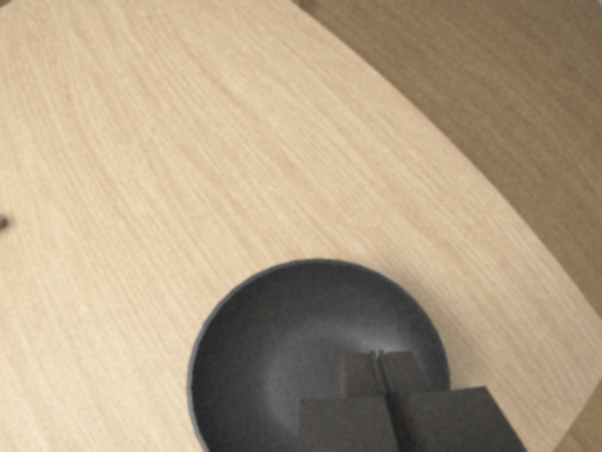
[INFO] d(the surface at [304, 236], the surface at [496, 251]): 16.5 centimeters
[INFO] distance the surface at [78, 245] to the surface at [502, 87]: 204.8 centimeters
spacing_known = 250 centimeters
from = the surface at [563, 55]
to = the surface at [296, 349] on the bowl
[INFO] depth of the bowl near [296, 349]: 23.1 centimeters
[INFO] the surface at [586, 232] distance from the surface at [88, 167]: 167.8 centimeters
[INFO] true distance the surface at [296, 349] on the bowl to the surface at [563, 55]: 250 centimeters
